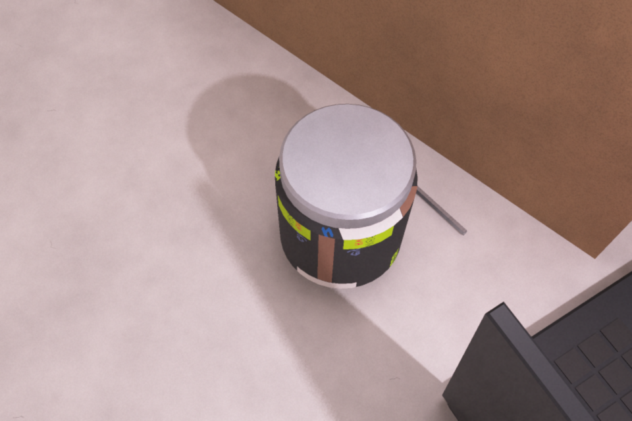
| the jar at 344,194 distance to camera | 35.3 cm. |
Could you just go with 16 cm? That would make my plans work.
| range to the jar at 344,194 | 35.3 cm. |
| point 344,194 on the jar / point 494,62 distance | 12.2 cm. |
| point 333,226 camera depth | 35.7 cm. |
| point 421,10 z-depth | 39.2 cm. |
